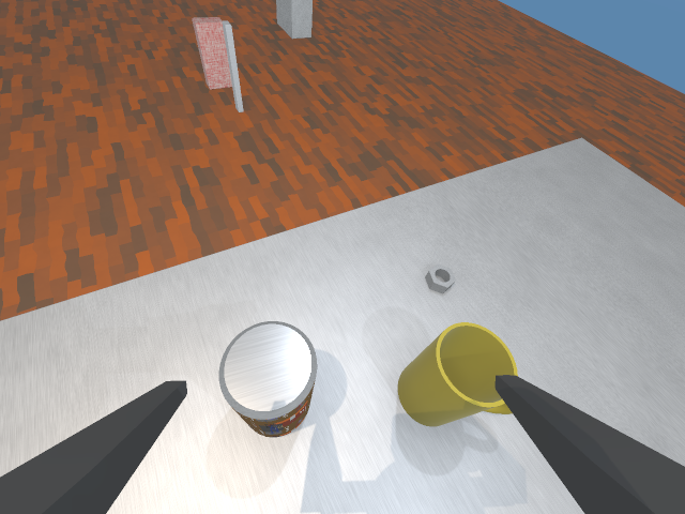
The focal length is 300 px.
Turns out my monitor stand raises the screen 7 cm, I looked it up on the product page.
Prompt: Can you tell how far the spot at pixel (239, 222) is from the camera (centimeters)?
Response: 133.3 cm

